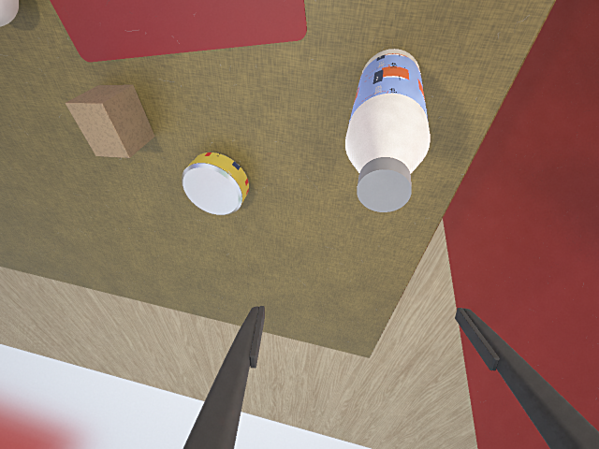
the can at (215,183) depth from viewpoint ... 40.2 cm.
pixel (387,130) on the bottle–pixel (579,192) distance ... 46.7 cm.
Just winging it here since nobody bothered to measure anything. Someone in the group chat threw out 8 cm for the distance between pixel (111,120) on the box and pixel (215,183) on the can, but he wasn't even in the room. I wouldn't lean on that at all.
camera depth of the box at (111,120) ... 34.6 cm.
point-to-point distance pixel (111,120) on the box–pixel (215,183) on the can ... 13 cm.
